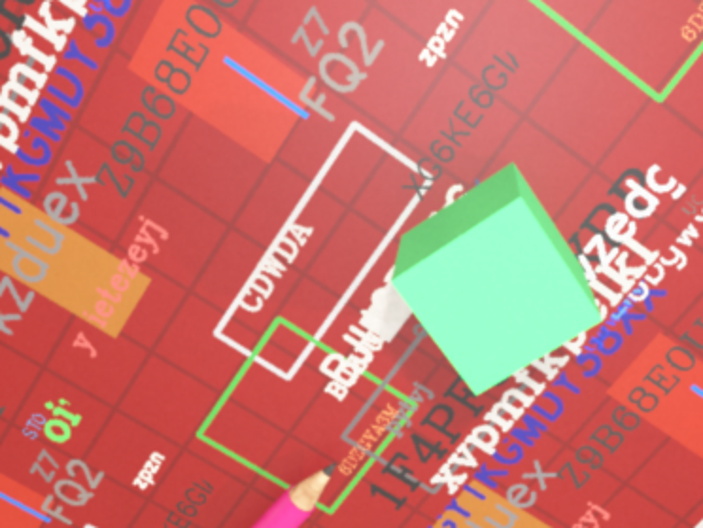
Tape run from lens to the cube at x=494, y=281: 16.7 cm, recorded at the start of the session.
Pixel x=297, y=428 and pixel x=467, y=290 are 7.5 cm apart.
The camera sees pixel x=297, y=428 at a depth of 22.1 cm.
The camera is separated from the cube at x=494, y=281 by 16.7 cm.
